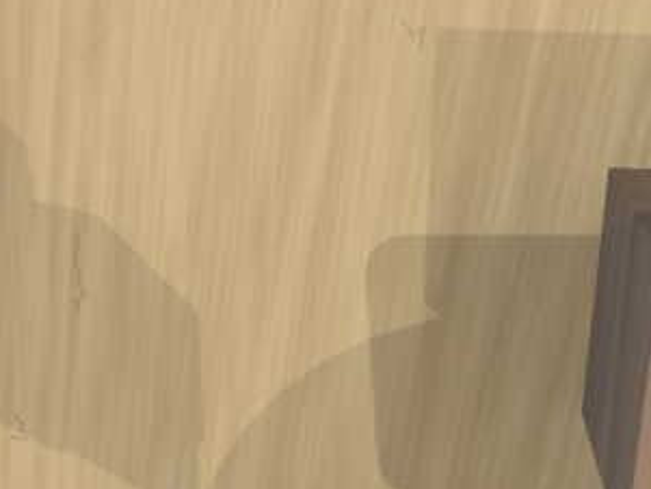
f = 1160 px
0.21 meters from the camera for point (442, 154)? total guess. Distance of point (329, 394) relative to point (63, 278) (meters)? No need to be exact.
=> Looks like 0.04 meters.
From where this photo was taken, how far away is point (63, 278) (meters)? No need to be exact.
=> The camera is 0.17 meters from point (63, 278).
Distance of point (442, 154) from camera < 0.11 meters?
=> No
